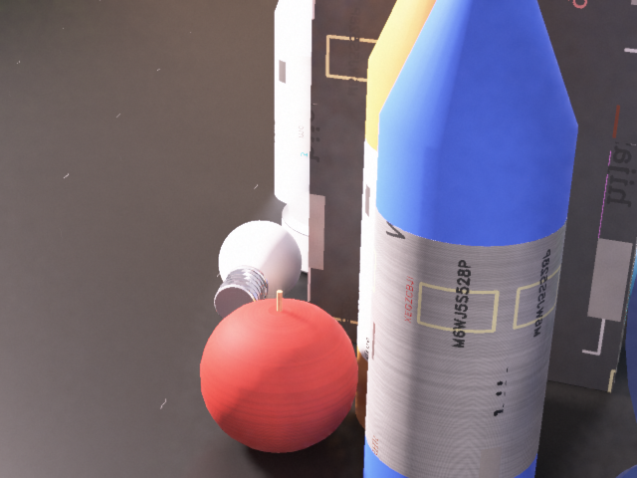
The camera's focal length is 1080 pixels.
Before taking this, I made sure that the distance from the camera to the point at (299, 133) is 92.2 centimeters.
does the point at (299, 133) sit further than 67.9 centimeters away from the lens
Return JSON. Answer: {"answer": true}
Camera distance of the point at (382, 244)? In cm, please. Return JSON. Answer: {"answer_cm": 49.9}
